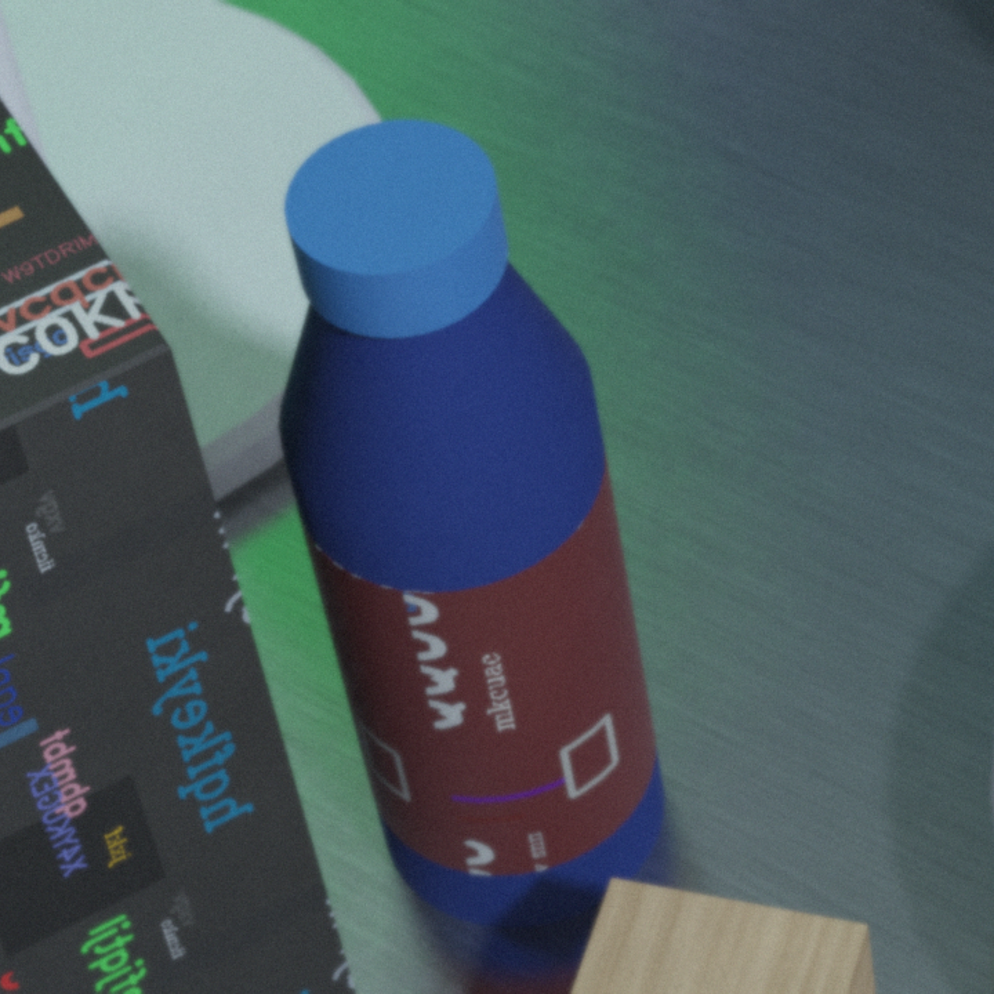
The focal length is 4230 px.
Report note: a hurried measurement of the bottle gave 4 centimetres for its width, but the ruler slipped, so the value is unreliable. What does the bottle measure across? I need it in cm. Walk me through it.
Distance from the camera ≈ 63.1 cm
Edge pixels: (309, 553), (612, 493)
Apparent size = √((612 - 309)² + (553 - 493)²) = 309 px
Real size = distance from the camera × apparent size / focal length = 63.1 × 309 / 4230 = 4.6 cm
